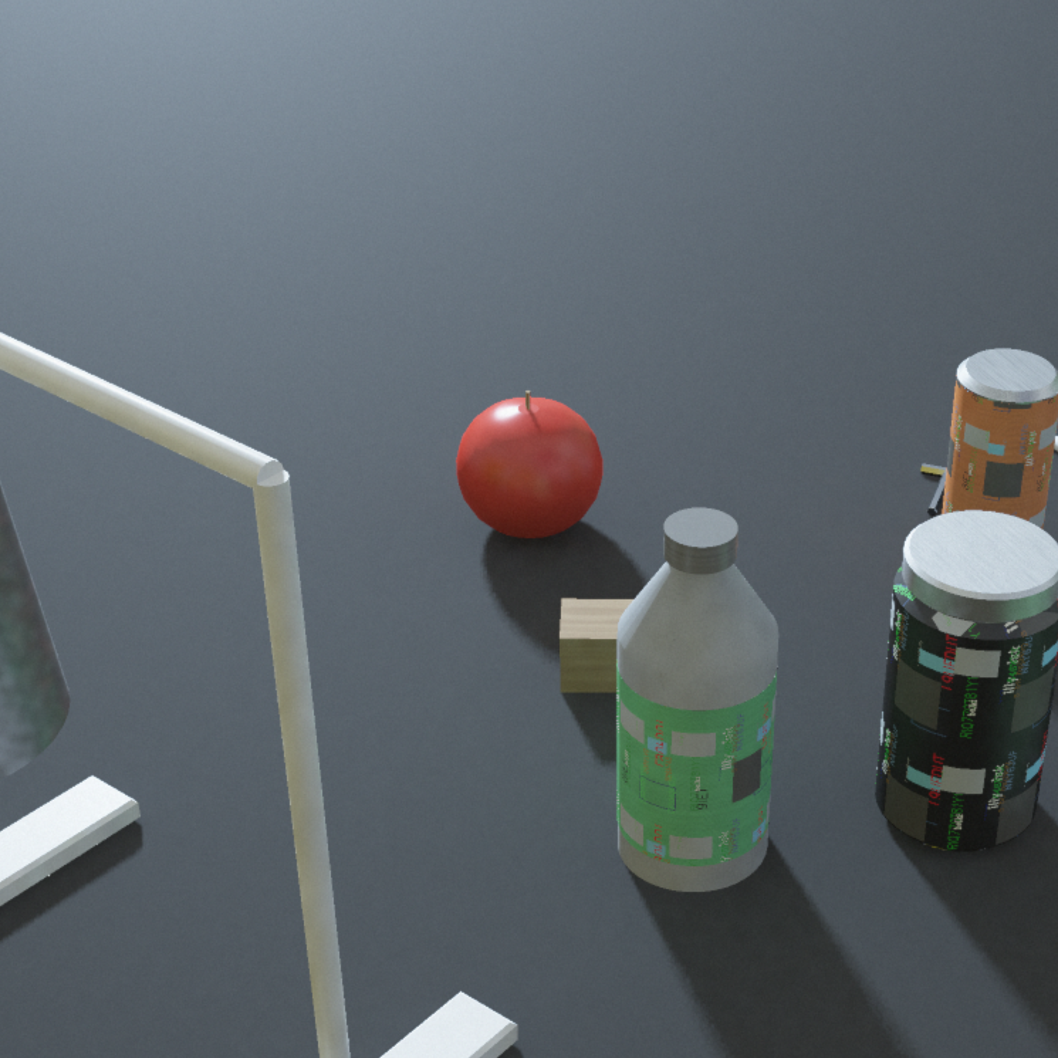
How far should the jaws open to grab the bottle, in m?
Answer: 0.065 m.
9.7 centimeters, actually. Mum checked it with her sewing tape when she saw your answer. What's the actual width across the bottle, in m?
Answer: 0.097 m.
